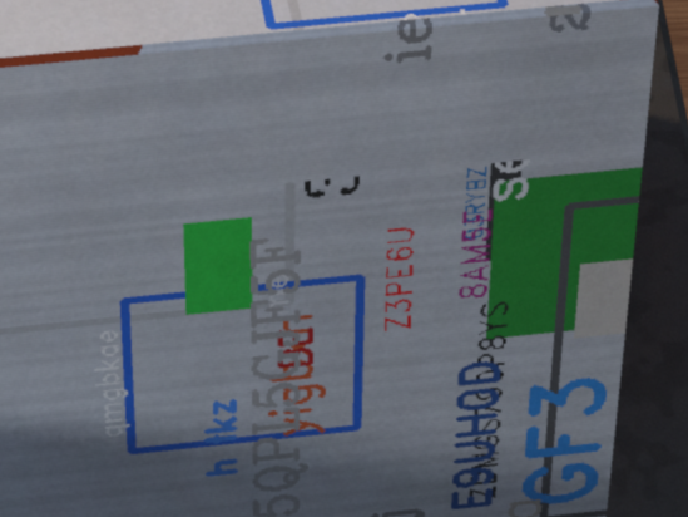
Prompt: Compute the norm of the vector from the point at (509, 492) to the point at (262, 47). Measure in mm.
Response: 90mm

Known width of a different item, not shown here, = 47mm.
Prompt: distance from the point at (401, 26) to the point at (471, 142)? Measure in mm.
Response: 21mm

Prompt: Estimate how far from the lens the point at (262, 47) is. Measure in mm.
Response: 385mm

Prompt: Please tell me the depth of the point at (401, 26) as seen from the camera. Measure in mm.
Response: 386mm

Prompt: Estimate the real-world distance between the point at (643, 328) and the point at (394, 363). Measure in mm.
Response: 165mm

